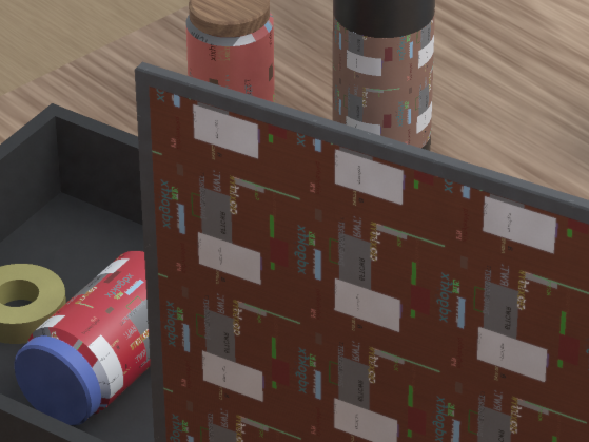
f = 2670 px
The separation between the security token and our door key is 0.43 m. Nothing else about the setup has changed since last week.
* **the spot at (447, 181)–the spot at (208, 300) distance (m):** 0.2
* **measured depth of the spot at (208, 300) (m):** 1.51
